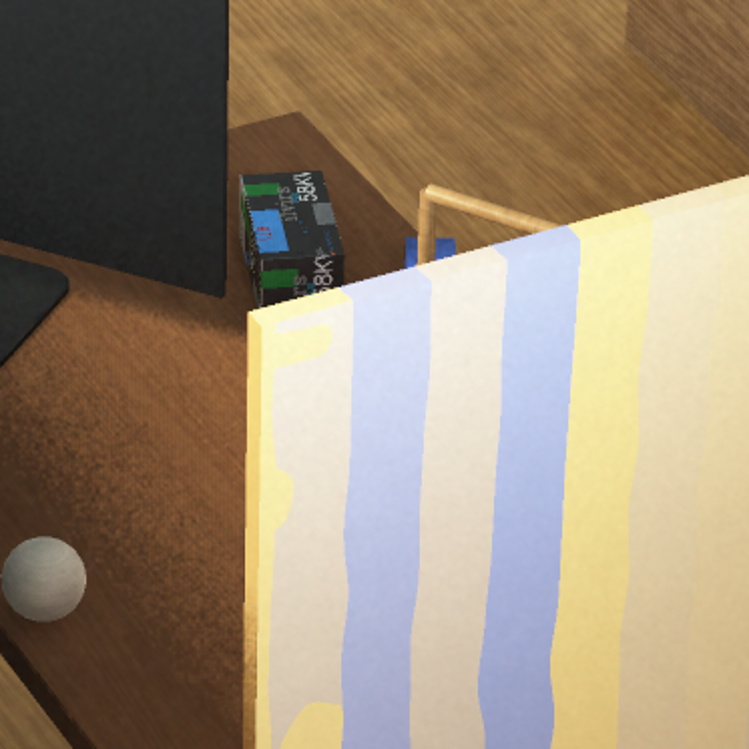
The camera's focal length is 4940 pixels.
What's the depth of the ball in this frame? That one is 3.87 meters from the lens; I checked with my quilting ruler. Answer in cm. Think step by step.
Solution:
Depth ≈ 387.0 cm (from the question)
There's nothing to calculate: the depth is 387.0 cm.
